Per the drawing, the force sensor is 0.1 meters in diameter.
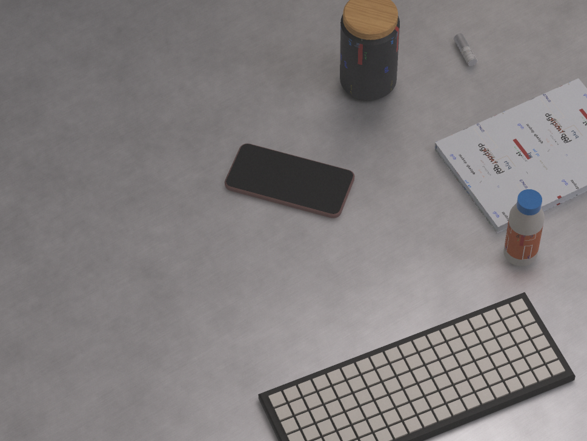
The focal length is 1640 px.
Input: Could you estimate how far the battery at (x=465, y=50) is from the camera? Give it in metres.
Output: about 2.26 meters
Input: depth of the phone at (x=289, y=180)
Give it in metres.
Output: about 2.14 meters
